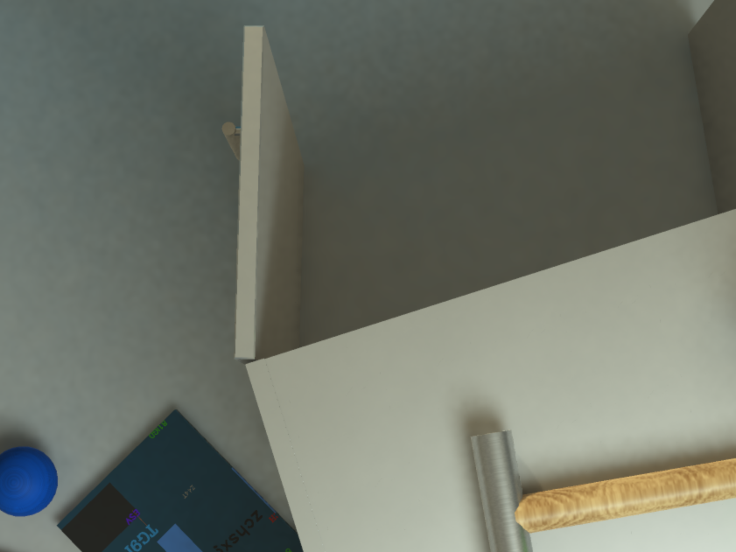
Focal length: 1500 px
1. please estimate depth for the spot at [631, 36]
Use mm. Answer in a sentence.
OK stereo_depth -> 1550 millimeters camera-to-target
The distance from the camera to the spot at [631, 36] is 1550 millimeters.
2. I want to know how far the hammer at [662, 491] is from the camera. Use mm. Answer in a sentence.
The camera sees the hammer at [662, 491] at a depth of 952 millimeters.
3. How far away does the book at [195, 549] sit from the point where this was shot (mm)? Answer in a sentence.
The book at [195, 549] has a depth from the camera of 1485 millimeters.
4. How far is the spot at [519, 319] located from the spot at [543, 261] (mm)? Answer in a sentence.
A straight line from the spot at [519, 319] to the spot at [543, 261] would be 544 millimeters long.
